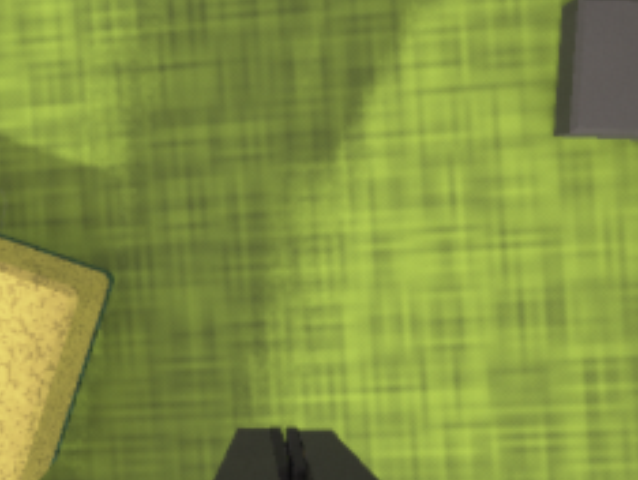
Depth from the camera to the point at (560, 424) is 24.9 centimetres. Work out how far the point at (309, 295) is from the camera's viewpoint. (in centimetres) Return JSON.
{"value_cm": 24}
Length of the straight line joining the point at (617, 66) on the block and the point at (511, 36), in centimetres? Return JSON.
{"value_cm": 3.5}
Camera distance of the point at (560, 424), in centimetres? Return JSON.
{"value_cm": 24.9}
